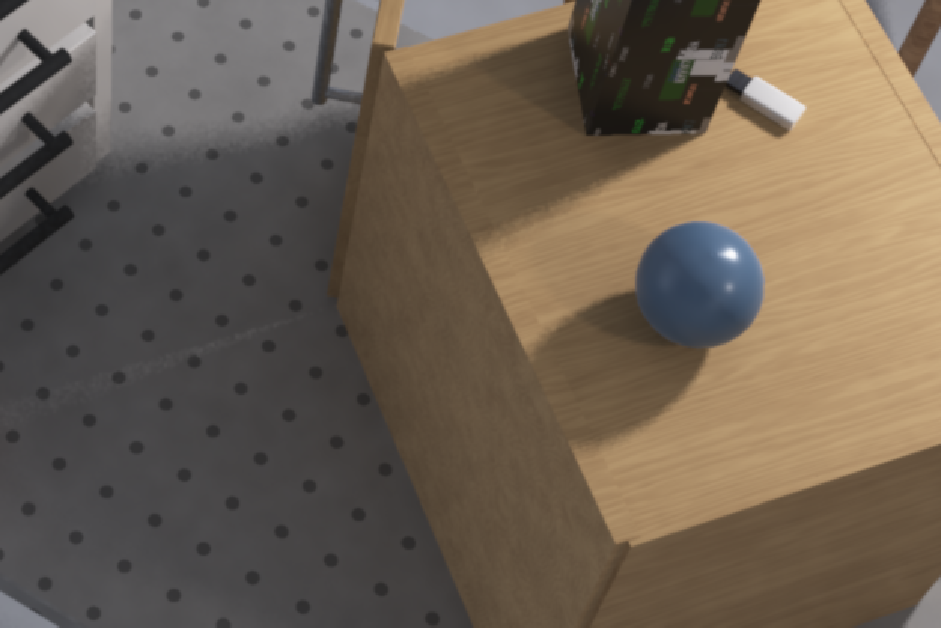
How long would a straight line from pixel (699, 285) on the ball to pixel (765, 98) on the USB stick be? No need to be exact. Roughly 0.17 m.
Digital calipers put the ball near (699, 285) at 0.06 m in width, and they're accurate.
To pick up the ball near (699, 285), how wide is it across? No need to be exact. 0.06 m
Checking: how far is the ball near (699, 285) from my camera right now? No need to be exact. 1.1 m from the camera.
